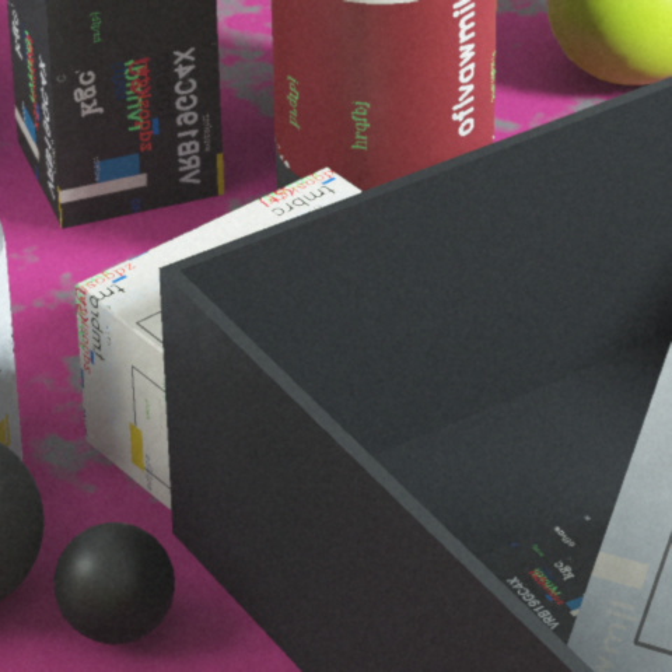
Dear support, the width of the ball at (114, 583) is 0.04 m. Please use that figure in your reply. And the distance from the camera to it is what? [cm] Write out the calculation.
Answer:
Actual size ≈ 4.0 cm (your figure)
Endpoints: (53, 583), (174, 583)
Size in the image = 174 − 53 = 121 px
Focal length ≈ 3650 px
Distance = focal length × actual size / size in the image = 3650 × 4.0 / 121 = 120.7 cm
